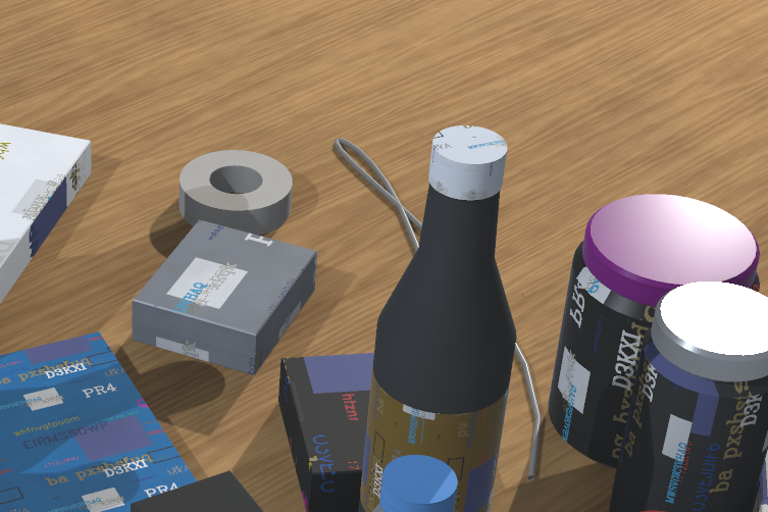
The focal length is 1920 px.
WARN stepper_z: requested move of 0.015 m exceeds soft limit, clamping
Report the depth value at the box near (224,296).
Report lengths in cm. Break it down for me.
True size ≈ 8.1 cm
Opposite edges: (153, 274), (295, 316)
Apparent size = √((295 − 153)² + (316 − 274)²) = 148 px
Distance from the camera = focal length × true size / apparent size = 1920 × 8.1 / 148 = 105.1 cm
